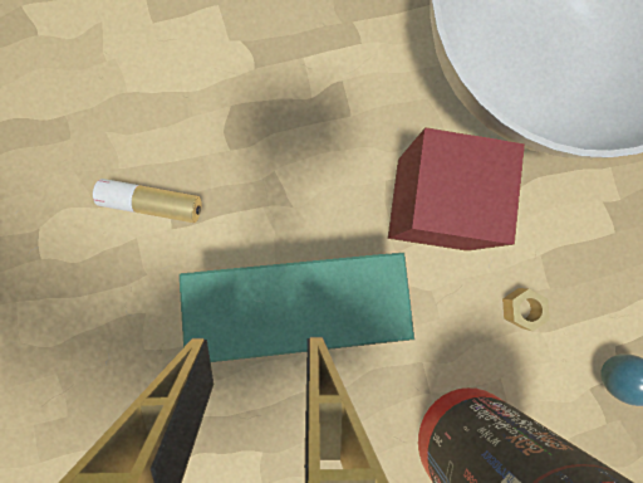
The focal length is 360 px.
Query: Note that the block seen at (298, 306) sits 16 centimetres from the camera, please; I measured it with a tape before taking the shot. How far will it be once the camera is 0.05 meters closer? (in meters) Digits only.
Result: 0.11
